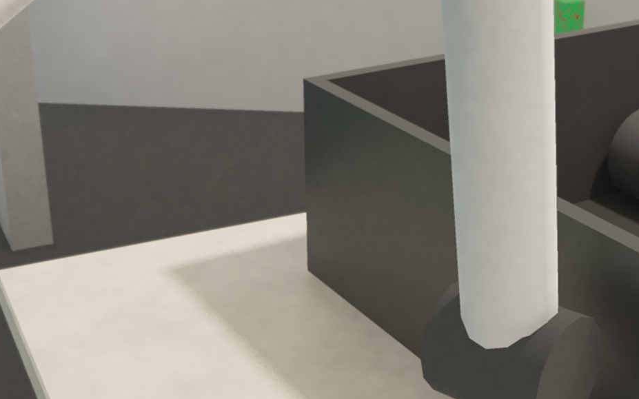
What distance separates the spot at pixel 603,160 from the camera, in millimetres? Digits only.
1112

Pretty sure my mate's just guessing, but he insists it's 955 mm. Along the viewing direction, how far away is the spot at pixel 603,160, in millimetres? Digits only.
1112

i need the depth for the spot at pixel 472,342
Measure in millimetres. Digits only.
630

